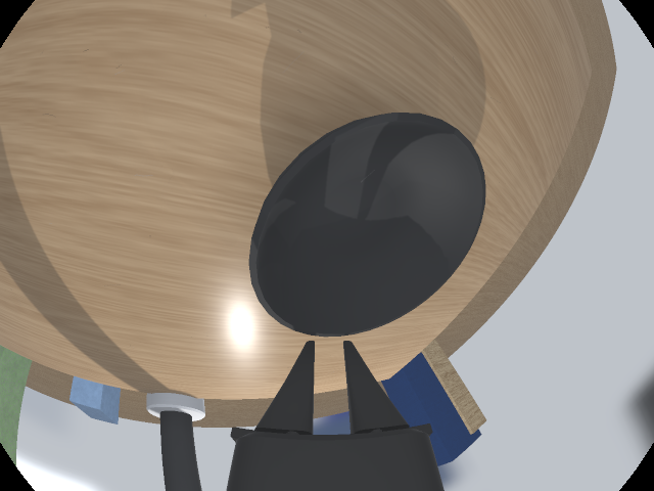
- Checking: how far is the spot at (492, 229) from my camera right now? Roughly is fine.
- 9in
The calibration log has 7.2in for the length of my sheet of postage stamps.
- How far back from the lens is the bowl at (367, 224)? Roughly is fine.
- 6in
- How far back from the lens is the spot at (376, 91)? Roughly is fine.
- 4in
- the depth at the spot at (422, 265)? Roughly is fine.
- 6in
